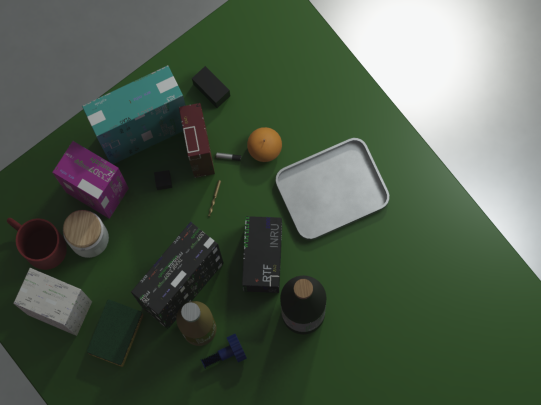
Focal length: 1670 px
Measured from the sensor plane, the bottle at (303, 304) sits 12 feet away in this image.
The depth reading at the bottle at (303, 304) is 12 feet.
